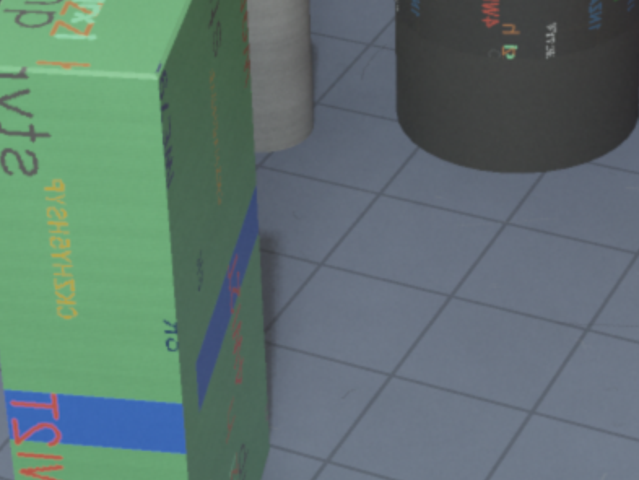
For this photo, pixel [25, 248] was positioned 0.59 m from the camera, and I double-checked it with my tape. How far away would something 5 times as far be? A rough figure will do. That would be 2.95 m.
